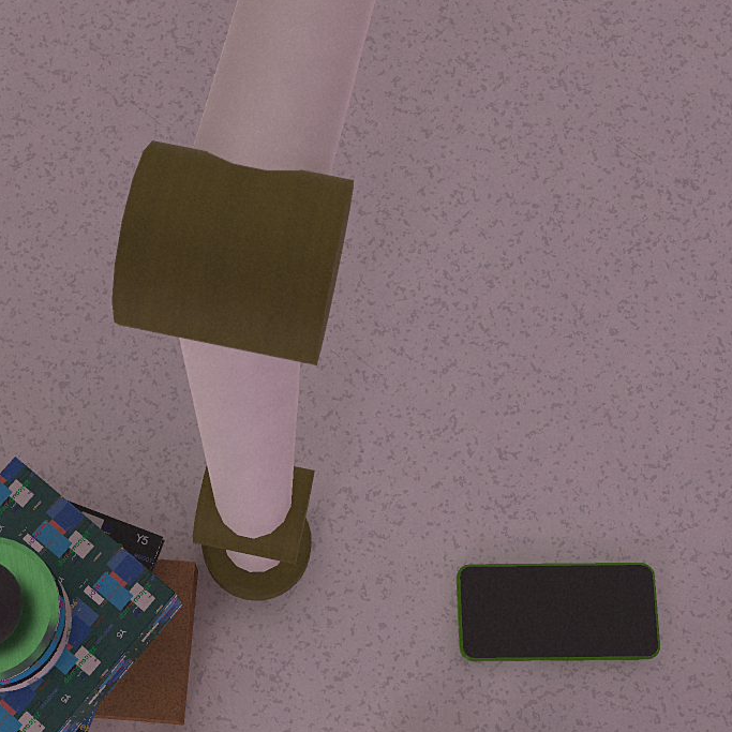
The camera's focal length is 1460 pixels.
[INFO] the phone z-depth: 41in
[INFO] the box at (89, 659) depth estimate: 35.7in
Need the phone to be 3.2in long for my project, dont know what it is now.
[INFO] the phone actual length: 5.6in
